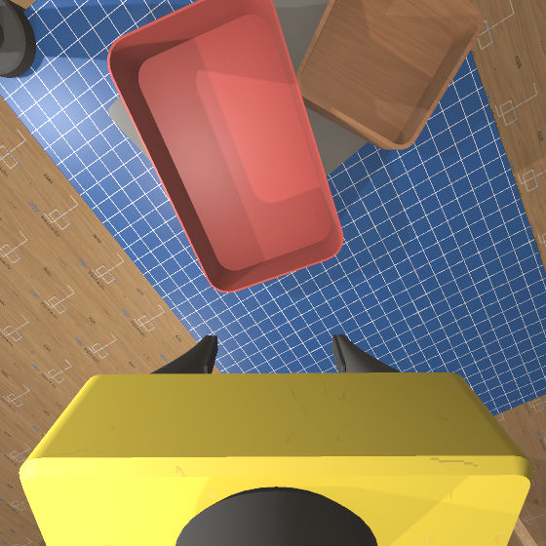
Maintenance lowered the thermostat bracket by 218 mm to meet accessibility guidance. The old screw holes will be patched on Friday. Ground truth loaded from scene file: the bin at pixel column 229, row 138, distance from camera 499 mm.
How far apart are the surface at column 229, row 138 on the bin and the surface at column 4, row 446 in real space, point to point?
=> 2581 mm
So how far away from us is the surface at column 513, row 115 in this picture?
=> 1412 mm
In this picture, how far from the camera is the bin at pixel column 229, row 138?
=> 499 mm
